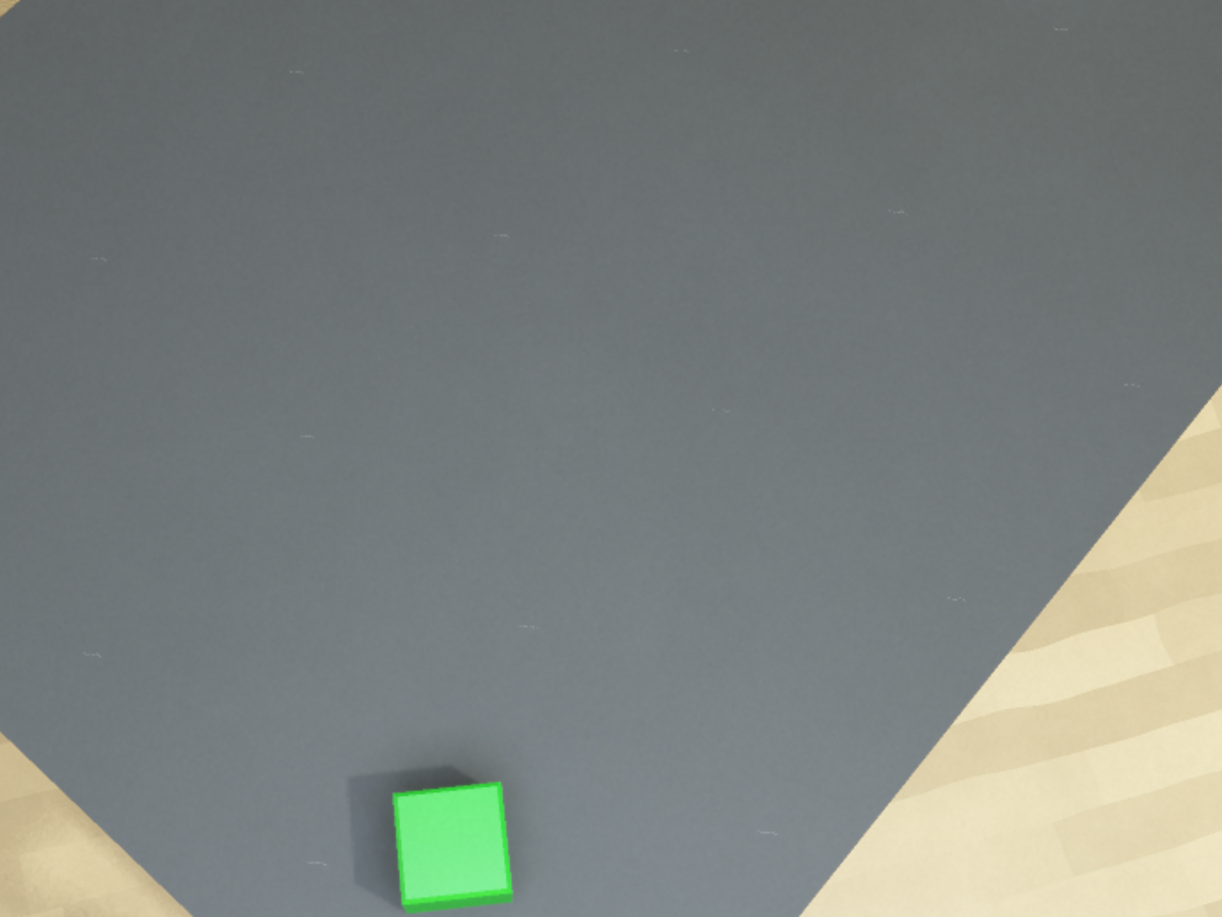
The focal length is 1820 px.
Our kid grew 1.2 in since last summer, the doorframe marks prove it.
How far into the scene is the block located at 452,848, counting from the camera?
13 in
